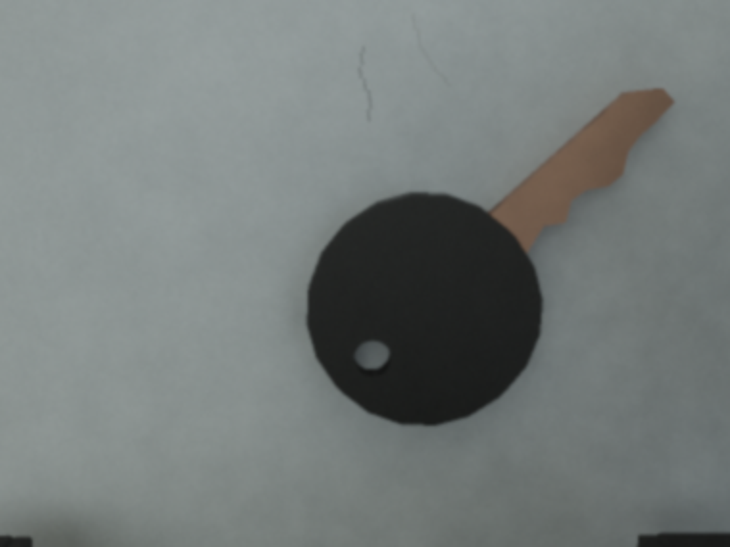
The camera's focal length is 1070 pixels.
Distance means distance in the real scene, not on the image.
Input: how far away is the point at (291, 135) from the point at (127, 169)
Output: Approx. 0.7 in
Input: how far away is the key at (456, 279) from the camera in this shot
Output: Approx. 4.5 in
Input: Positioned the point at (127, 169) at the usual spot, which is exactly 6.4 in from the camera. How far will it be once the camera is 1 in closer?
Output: 5.4 in
